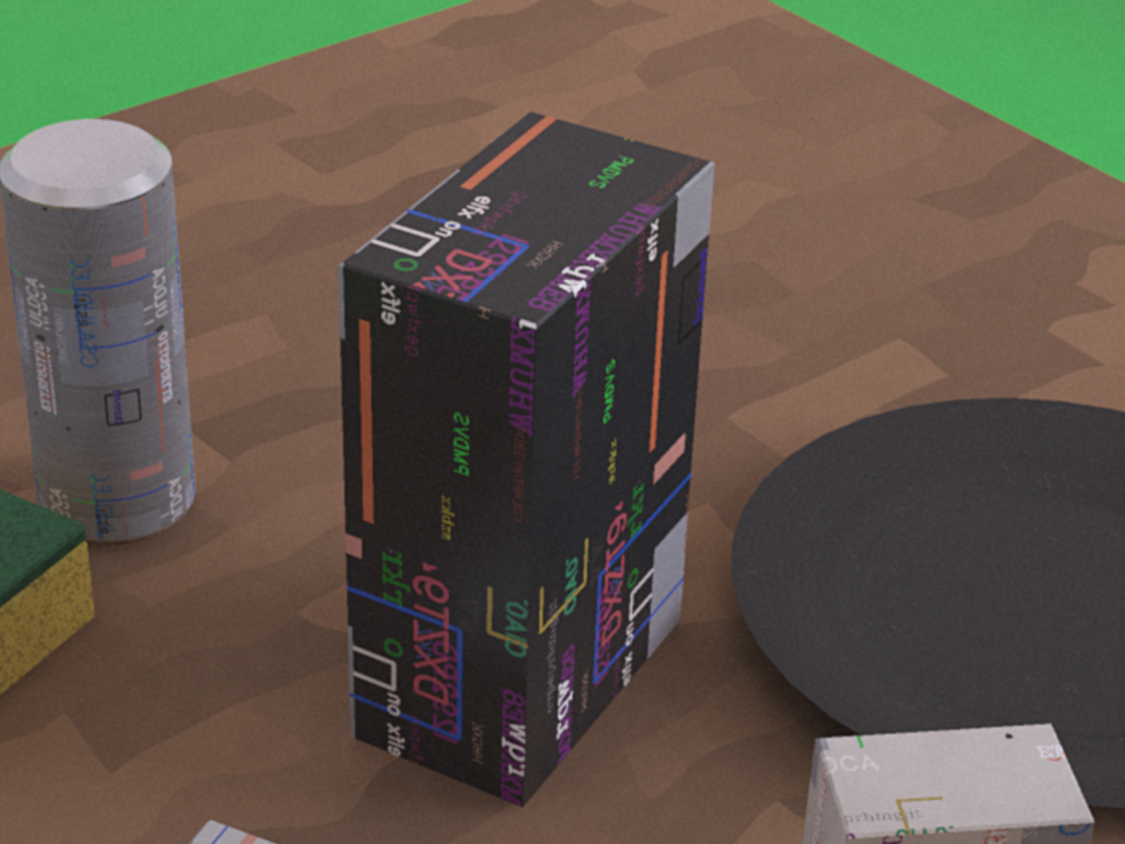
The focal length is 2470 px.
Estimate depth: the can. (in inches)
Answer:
30.1 inches
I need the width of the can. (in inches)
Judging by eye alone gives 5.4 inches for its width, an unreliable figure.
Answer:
2 inches
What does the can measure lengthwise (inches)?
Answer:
5.5 inches
